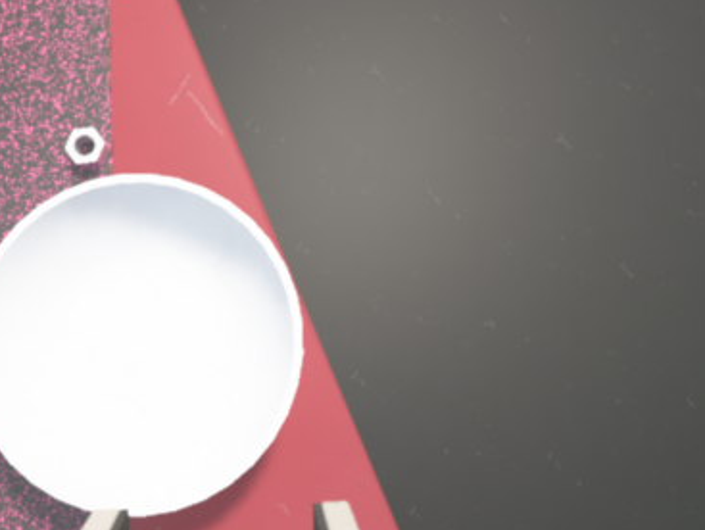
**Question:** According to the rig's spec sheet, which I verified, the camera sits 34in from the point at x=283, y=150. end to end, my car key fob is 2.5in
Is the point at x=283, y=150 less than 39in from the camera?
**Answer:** Yes

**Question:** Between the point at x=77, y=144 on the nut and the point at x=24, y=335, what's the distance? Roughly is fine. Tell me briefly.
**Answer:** It comes to 3in.

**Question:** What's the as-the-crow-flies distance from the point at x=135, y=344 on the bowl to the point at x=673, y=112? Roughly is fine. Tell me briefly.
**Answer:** Straight line: 38in.

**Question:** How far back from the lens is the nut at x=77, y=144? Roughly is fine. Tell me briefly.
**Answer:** Depth: 8in.

